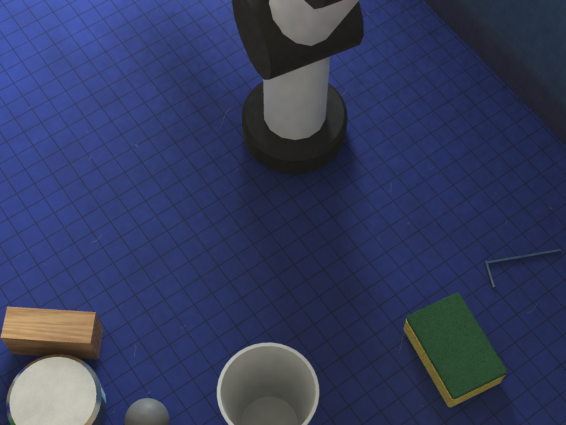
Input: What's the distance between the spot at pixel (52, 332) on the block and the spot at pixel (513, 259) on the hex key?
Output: About 45.1 cm.
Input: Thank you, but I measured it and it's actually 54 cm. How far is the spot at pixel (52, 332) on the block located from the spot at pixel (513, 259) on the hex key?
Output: 54 cm.
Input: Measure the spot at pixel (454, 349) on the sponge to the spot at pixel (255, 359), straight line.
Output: About 22.9 cm.
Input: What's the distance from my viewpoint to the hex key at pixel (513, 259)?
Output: About 115.6 cm.
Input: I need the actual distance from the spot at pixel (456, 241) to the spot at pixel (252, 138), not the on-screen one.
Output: About 27.7 cm.
